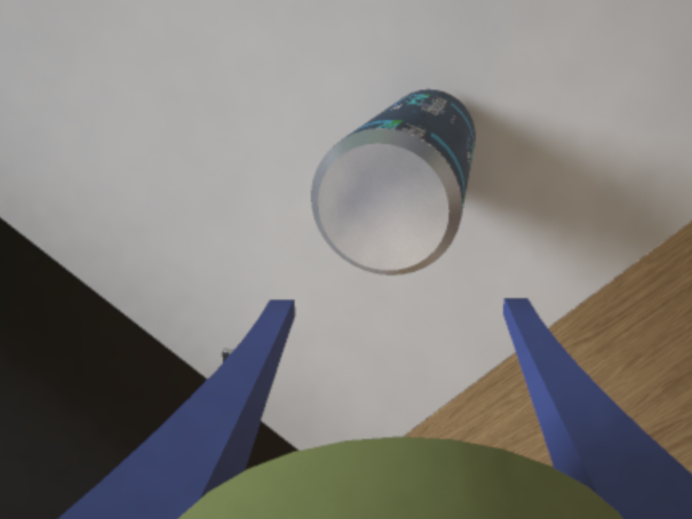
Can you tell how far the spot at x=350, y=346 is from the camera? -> The distance from the camera to the spot at x=350, y=346 is 36.1 centimetres.
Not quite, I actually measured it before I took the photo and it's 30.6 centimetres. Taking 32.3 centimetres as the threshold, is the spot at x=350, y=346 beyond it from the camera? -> no
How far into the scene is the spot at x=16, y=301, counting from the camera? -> The camera depth at the spot at x=16, y=301 is 40.4 centimetres.
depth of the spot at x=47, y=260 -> In camera coordinates, the spot at x=47, y=260 has a depth of 44.3 centimetres.
